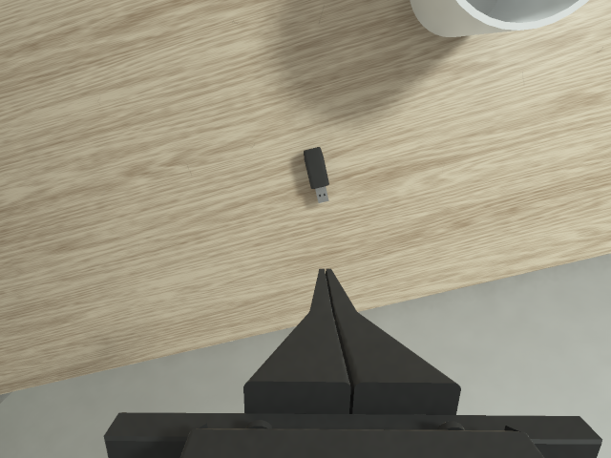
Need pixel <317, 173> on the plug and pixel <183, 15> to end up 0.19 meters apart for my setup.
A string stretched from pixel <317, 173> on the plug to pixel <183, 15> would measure 0.14 meters.
